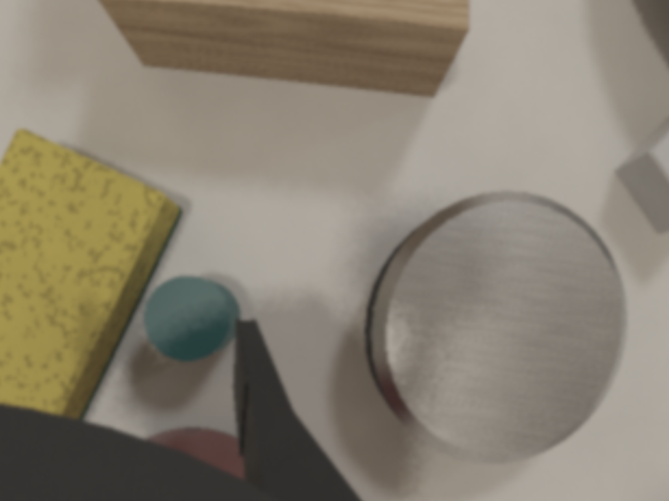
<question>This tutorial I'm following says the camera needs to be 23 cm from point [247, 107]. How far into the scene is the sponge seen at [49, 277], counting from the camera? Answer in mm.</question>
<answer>194 millimeters</answer>
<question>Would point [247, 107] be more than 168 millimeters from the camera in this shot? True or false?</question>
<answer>true</answer>
